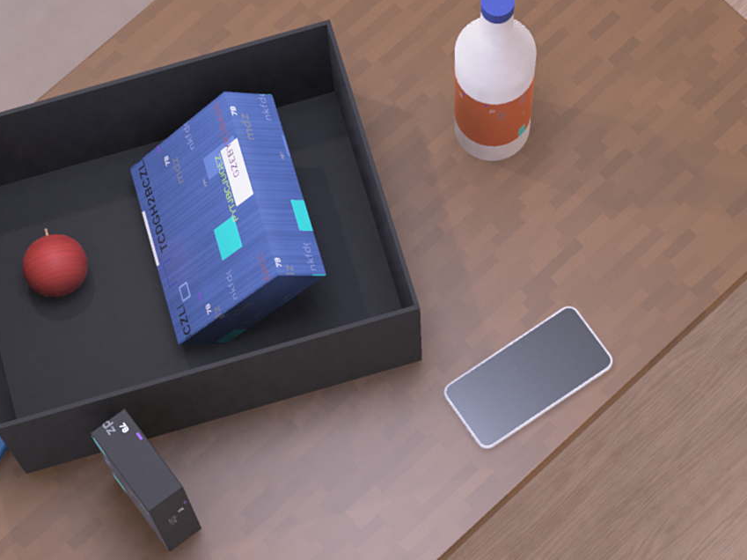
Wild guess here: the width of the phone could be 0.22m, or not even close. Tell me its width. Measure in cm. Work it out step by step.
Depth ≈ 234.2 cm
Edges: (507, 345), (549, 409)
Apparent size = √((549 - 507)² + (409 - 345)²) = 77 px
Focal length ≈ 2420 px
Physical size = depth · apparent size / focal length = 234.2 · 77 / 2420 = 7.5 cm
